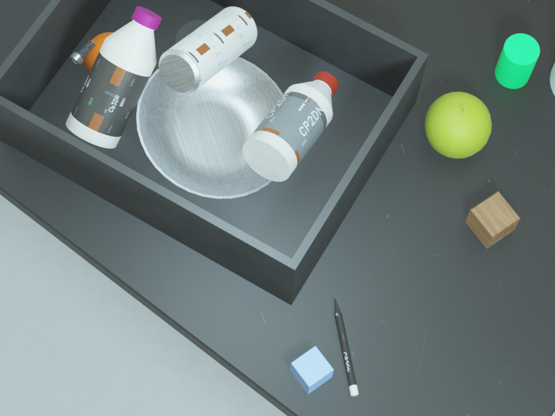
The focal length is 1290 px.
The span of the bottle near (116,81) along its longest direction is 0.5 ft.
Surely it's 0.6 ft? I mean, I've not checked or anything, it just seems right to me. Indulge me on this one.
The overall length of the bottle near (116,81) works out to 0.5 ft.
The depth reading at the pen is 4.7 ft.
